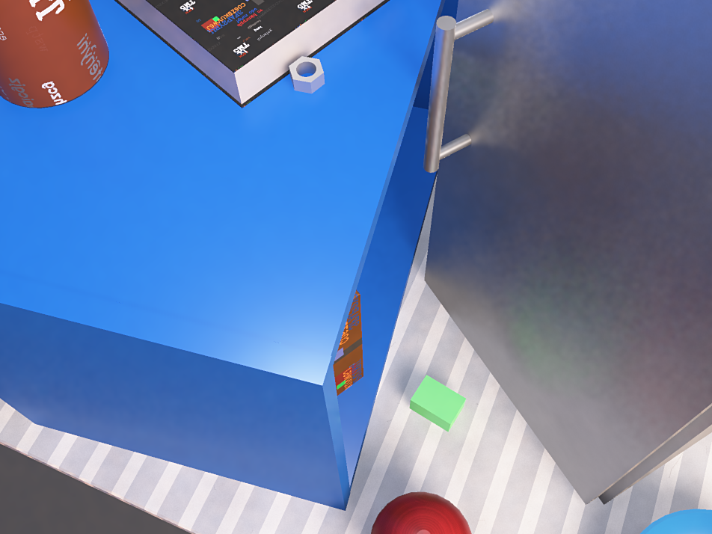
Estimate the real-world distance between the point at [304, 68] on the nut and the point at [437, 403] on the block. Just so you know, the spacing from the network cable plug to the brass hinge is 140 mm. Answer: About 341 mm
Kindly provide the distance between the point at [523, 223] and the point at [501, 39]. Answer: About 133 mm
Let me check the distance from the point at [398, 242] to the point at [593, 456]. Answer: About 287 mm
